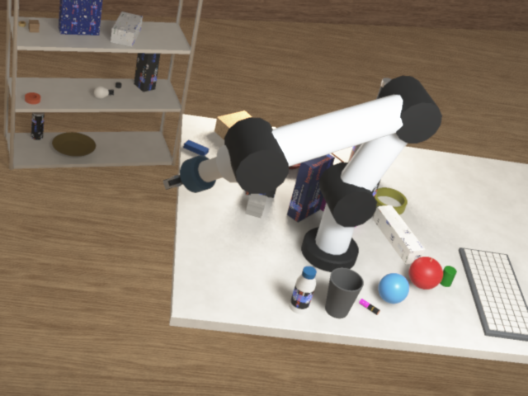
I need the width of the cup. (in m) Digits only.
0.07
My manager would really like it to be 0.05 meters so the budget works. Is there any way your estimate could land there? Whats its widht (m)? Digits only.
0.07
